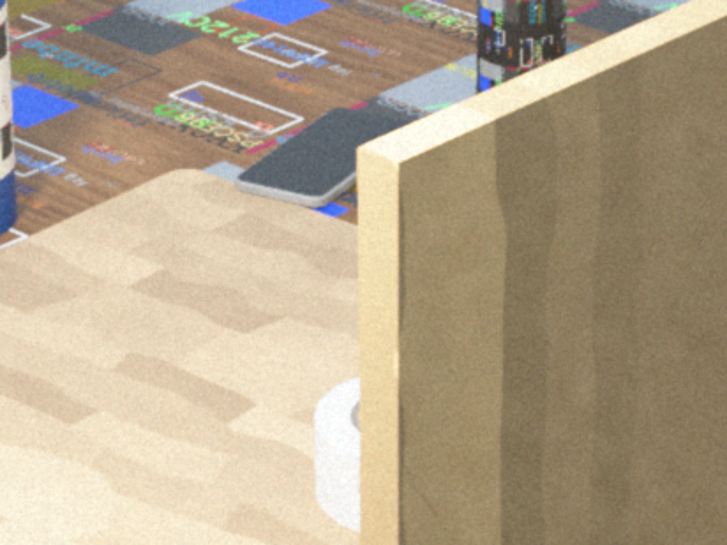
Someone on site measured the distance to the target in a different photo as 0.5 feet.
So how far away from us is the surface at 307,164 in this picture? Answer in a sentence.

The surface at 307,164 is at a depth of 7.9 feet.

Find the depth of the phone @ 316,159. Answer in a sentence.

The phone @ 316,159 is at a depth of 8 feet.

